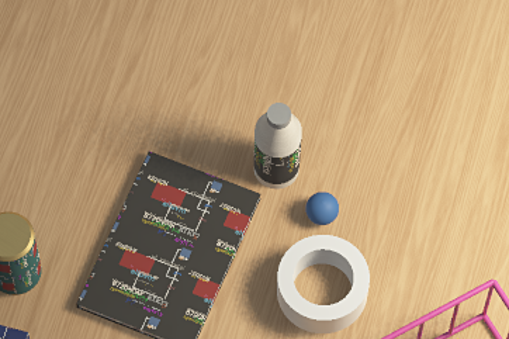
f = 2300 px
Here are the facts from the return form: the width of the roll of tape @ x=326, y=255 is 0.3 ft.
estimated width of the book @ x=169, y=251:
0.4 ft
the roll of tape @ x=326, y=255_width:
0.3 ft
